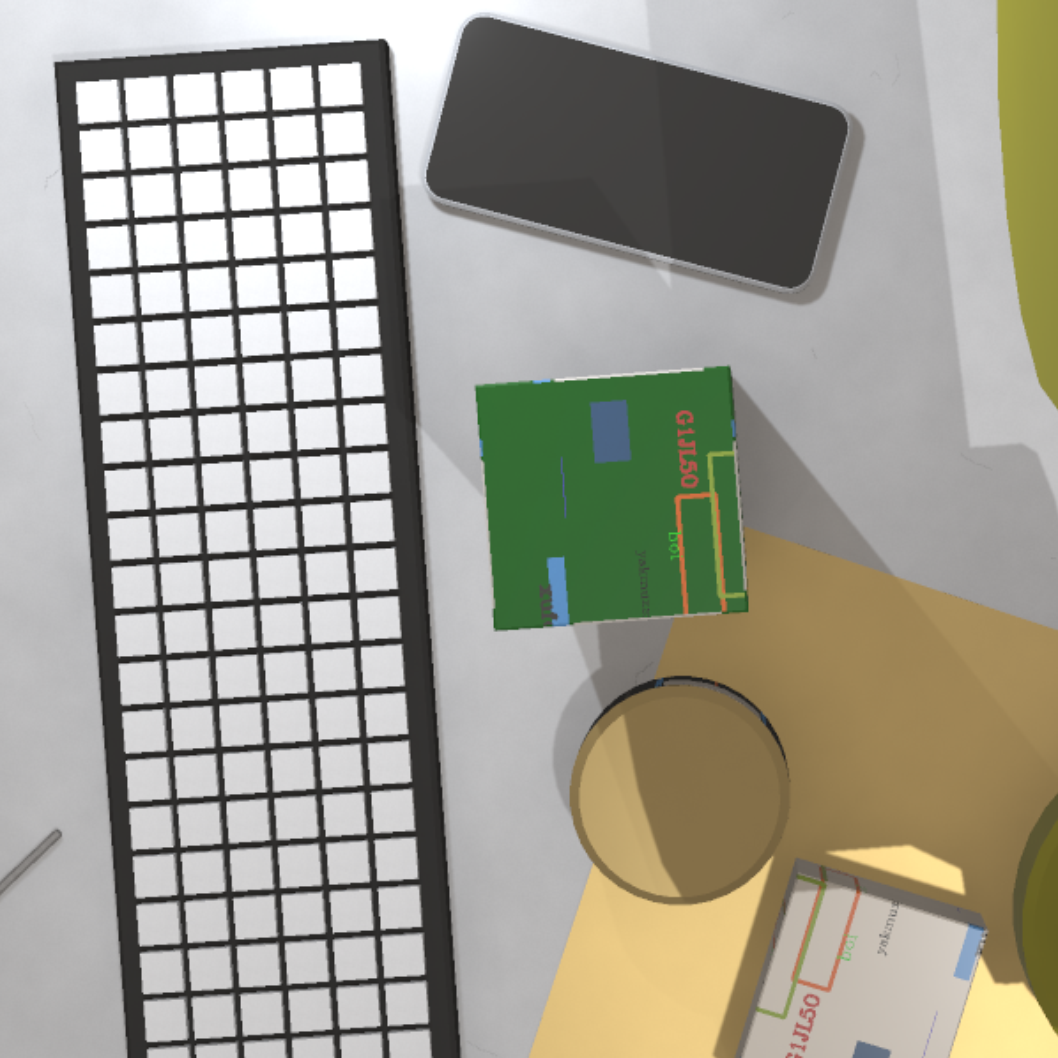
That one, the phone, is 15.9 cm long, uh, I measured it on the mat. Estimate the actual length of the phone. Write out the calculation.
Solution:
Physical size = 15.9 cm, as given
No estimate is needed, so the answer is 15.9 cm.
